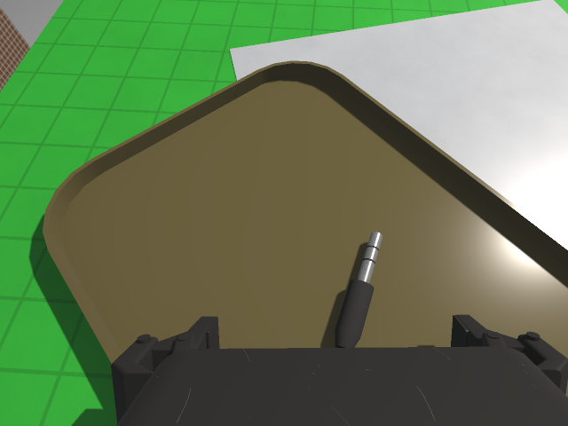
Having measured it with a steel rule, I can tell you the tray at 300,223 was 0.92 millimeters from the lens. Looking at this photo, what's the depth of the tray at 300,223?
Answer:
It looks closer to 207 millimeters, so I'd double-check that 0.92 millimeters.
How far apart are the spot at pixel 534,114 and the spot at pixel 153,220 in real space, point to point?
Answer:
Just about 254 millimeters.
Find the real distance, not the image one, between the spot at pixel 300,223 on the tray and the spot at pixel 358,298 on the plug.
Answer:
Estimated: 56 millimeters.
